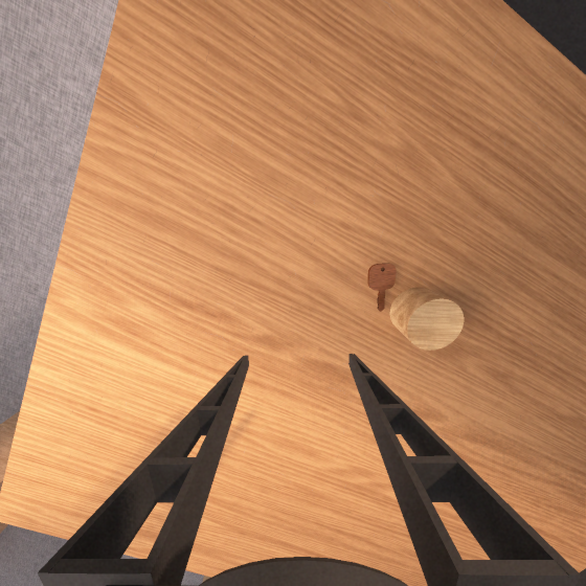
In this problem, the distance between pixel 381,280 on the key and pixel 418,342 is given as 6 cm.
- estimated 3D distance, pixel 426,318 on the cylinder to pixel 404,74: 18 cm
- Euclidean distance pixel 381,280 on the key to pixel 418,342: 6 cm
